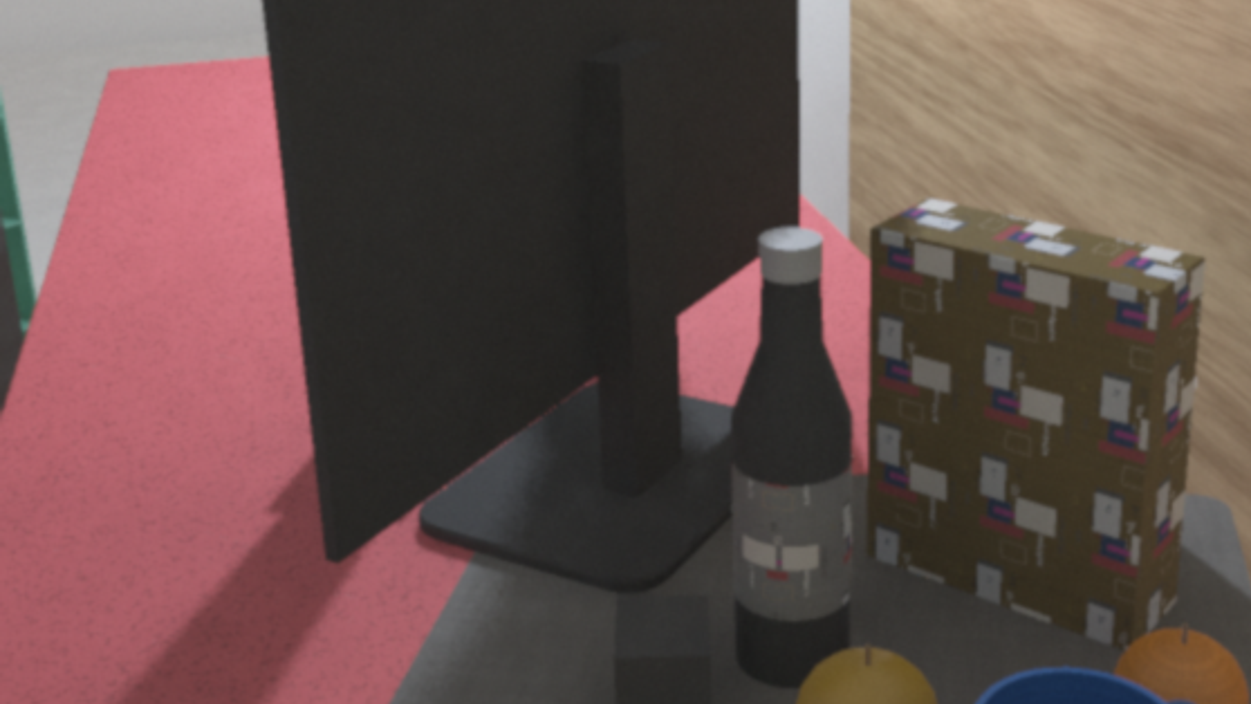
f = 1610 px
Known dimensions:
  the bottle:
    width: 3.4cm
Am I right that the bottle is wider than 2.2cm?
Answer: yes
